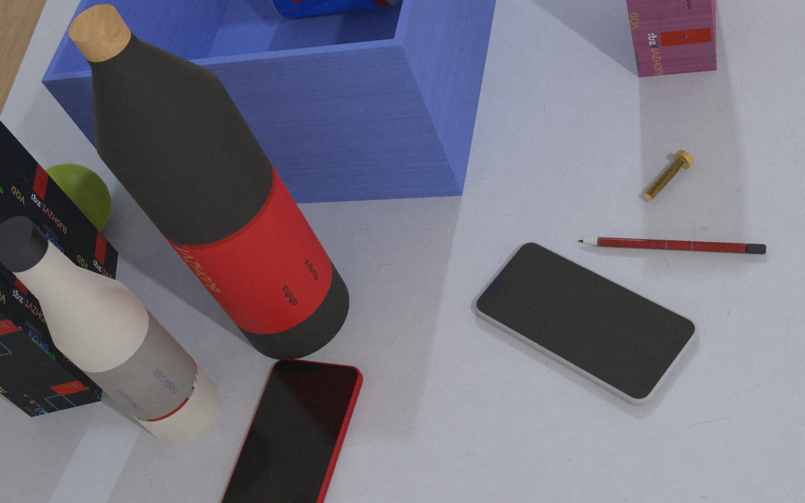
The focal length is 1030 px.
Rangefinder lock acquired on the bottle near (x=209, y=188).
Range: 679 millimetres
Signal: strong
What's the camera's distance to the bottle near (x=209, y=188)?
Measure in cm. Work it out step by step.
Distance ~ 67.9 cm (your figure)
No estimate is needed, so the answer is 67.9 cm.
